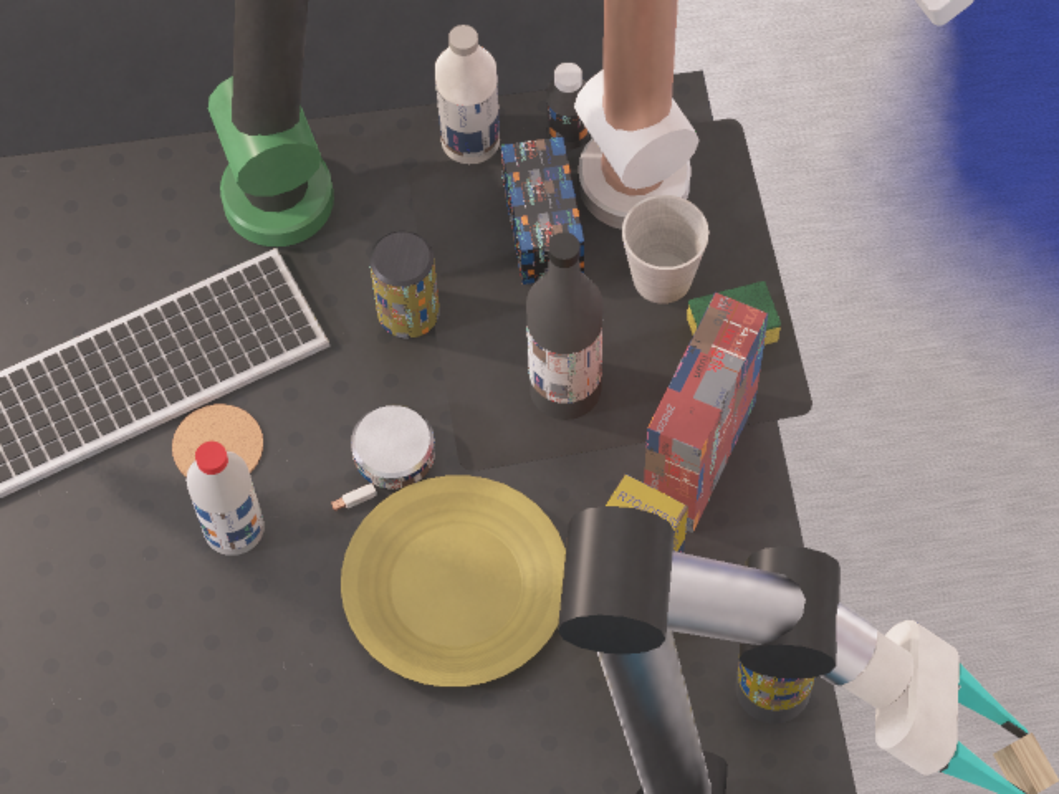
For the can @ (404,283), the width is 0.06 meters.
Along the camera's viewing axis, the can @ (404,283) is 2.48 meters out.
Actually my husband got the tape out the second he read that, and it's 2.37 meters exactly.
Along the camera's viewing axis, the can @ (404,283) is 2.37 meters out.
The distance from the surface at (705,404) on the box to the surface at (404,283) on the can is 0.34 meters.
